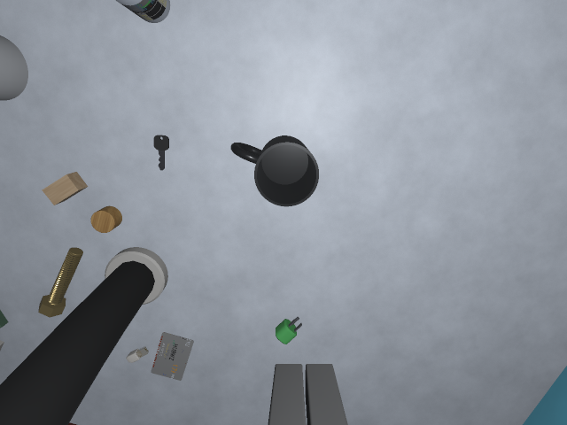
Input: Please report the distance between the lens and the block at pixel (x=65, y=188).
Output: around 47.1 cm
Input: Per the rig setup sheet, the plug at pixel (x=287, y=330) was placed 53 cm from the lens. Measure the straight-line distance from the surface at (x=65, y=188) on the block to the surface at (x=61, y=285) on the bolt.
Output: around 15.2 cm
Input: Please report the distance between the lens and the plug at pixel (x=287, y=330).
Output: 53 cm
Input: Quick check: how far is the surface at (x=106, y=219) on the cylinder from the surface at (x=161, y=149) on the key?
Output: around 12.5 cm
